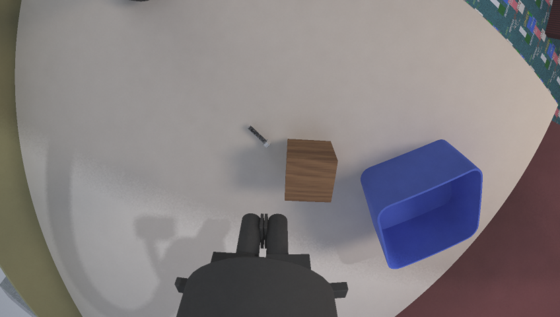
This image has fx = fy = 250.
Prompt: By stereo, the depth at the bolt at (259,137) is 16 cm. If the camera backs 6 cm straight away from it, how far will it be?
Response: 22 cm

